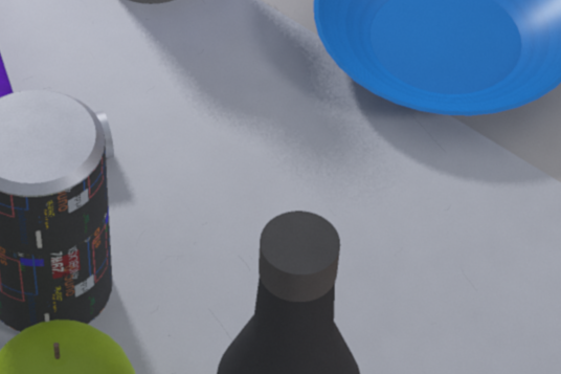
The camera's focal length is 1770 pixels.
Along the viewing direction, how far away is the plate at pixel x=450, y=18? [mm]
1056 mm

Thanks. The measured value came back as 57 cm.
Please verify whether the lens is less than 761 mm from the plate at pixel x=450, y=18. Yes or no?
Yes

